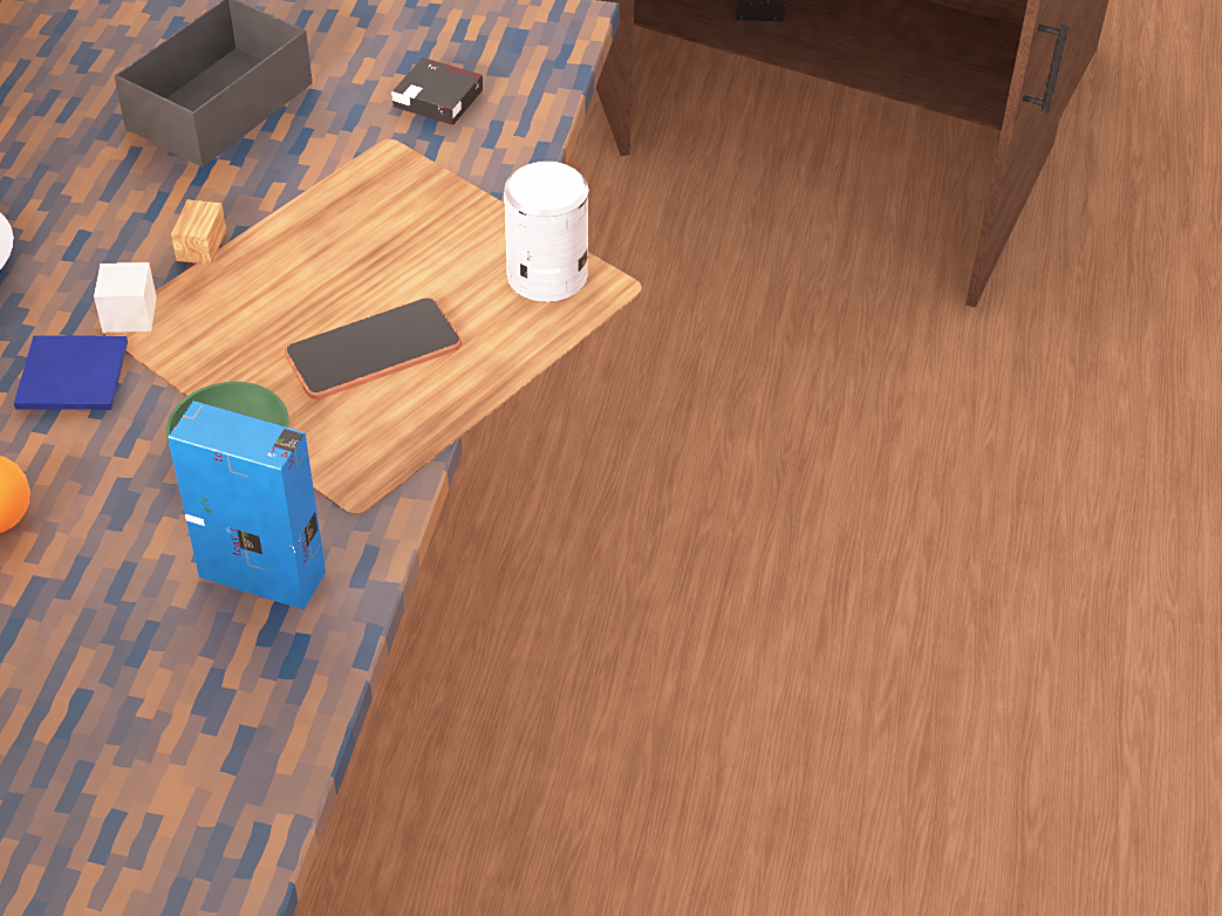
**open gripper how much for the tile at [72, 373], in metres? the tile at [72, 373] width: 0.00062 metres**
0.00062 metres can't be right. It looks like about 0.09 metres.

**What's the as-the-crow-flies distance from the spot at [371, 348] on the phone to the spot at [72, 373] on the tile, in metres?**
0.26 metres

